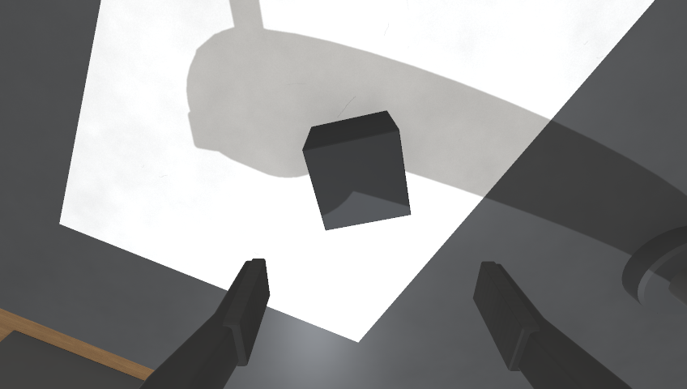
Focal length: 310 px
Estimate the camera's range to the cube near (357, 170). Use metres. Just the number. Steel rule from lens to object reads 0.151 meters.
0.151
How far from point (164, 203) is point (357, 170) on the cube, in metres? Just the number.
0.146
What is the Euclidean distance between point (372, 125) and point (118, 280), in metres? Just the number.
0.237
